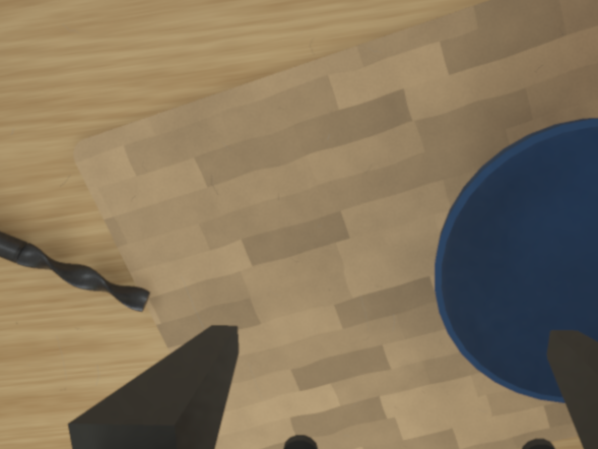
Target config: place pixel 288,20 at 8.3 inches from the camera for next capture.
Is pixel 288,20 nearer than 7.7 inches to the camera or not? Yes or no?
no
